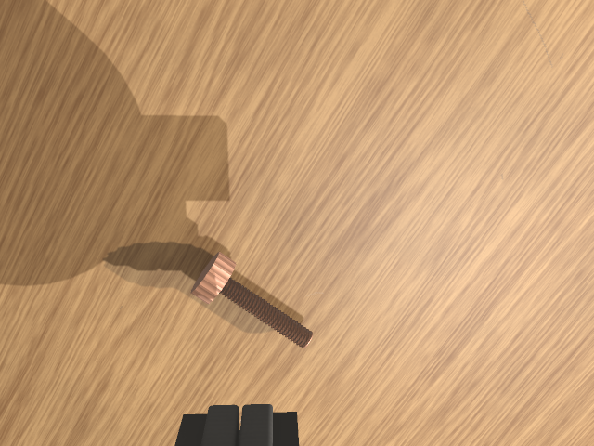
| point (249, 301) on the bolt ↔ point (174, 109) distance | 77 mm |
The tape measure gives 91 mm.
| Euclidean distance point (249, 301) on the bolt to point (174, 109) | 91 mm |
